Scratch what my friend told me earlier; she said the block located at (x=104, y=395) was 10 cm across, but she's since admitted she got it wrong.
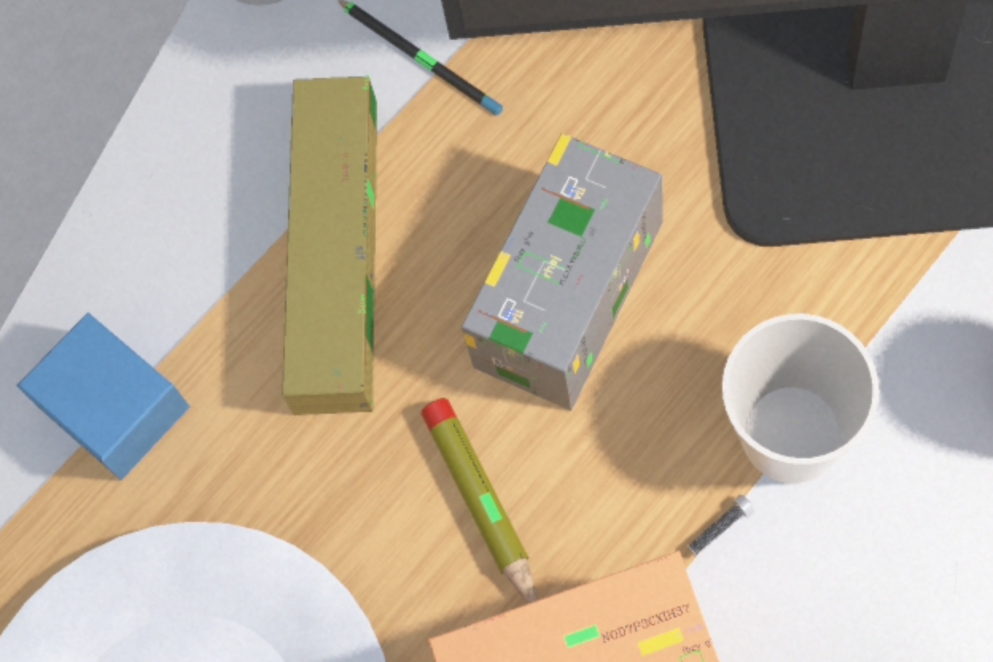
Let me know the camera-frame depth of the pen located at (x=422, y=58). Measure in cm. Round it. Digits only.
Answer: 119
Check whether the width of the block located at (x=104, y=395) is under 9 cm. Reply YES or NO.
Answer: YES
